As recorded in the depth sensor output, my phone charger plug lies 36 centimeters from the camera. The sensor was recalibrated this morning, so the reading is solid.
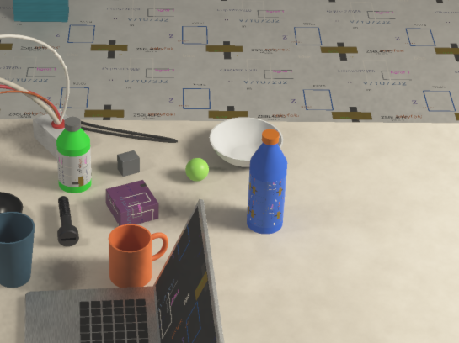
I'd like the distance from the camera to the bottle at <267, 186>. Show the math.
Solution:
Actual size ≈ 6.6 cm
Opposite edges: (248, 180), (285, 183)
Size in the image = sqrt((285 - 248)^2 + (183 - 180)^2) = 37 px
Focal length ≈ 1300 px
Distance from the camera = focal length * actual size / size in the image = 1300 * 6.6 / 37 = 231.9 cm
